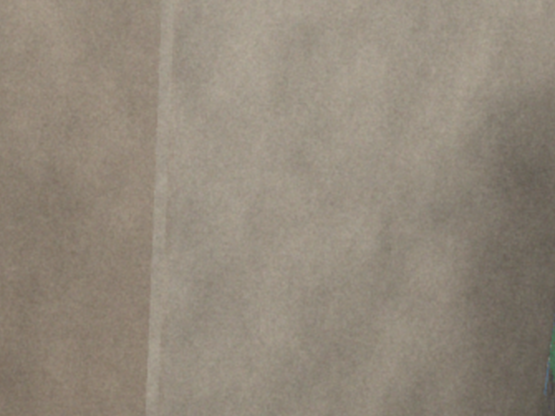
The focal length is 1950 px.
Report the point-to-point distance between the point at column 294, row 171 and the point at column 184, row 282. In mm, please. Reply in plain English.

From the point at column 294, row 171 to the point at column 184, row 282 it is 81 mm.

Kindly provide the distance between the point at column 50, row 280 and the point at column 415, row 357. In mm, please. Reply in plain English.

As the crow flies, the point at column 50, row 280 to the point at column 415, row 357 is 234 mm.

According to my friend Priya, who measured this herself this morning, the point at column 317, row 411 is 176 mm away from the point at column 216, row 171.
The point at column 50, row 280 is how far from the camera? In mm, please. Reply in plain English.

The range from the camera to the point at column 50, row 280 is 899 mm.

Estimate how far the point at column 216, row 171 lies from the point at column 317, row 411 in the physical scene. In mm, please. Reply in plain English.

The 3D distance between the point at column 317, row 411 and the point at column 216, row 171 comes to 176 mm.

